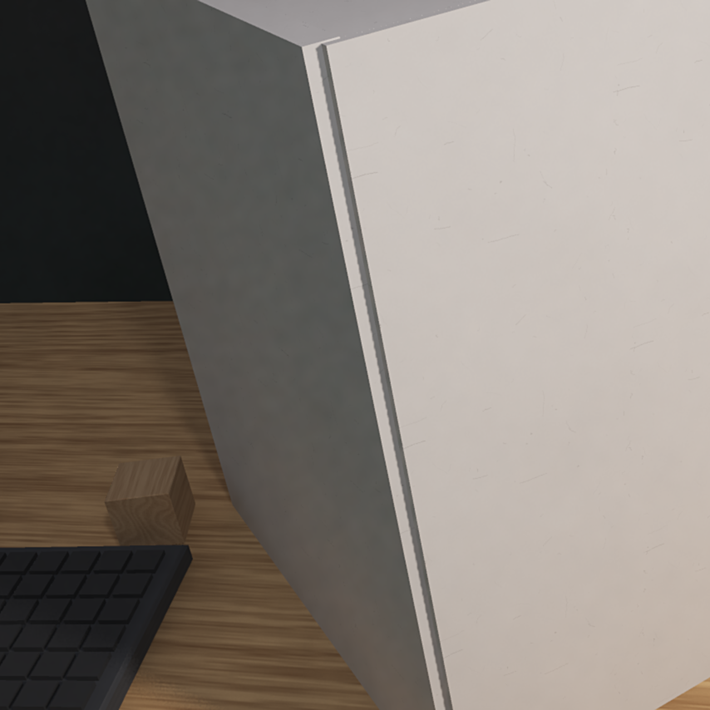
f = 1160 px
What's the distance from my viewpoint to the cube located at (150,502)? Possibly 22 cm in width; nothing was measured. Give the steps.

Physical size ≈ 5.0 cm
Edge pixels: (107, 508), (193, 498)
Apparent size = √((193 − 107)² + (508 − 498)²) = 87 px
Depth = focal length × physical size ÷ apparent size = 1160 × 5.0 ÷ 87 = 66.7 cm
